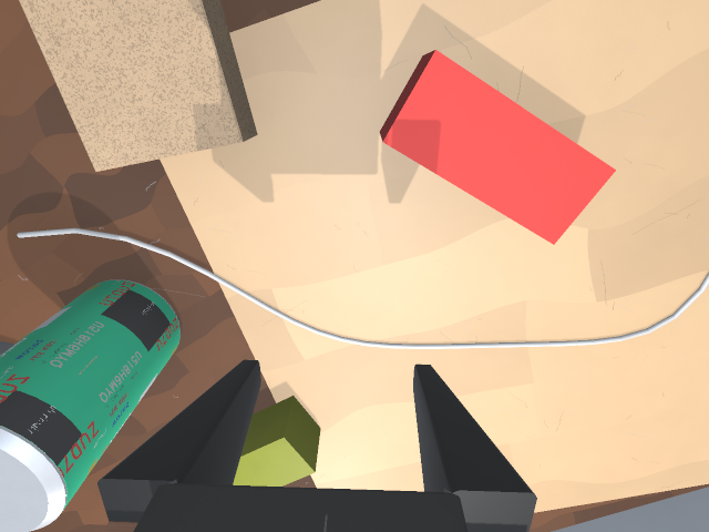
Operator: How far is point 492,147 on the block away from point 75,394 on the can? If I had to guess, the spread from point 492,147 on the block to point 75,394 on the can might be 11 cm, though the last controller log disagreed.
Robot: 21.2 cm
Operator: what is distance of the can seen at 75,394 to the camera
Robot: 17.9 cm
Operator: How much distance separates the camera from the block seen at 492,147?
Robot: 17.9 cm
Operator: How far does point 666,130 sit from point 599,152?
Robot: 3.3 cm
